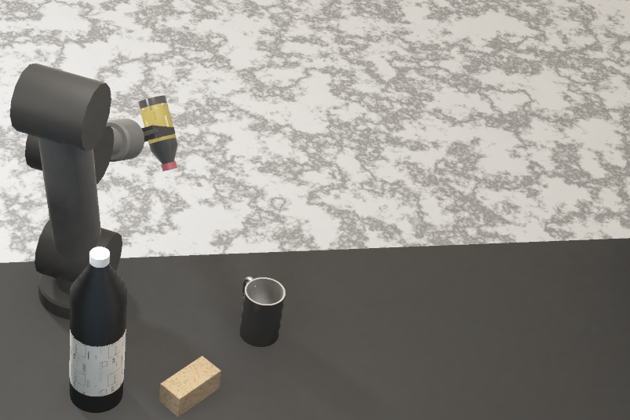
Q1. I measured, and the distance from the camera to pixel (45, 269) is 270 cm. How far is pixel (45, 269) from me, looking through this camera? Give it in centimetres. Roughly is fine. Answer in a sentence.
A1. Pixel (45, 269) is at a depth of 270 cm.

